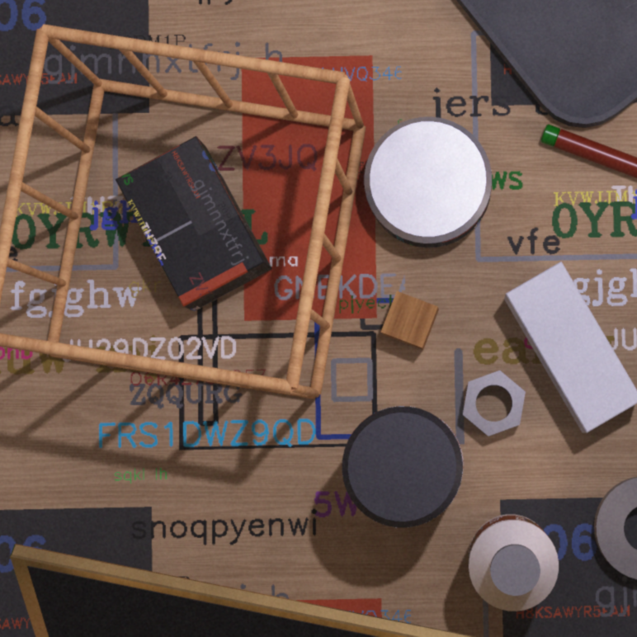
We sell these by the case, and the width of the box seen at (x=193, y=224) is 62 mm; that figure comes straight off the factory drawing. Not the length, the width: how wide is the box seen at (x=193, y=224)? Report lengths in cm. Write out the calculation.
Actual span ≈ 6.2 cm (your figure)
No estimate is needed, so the answer is 6.2 cm.
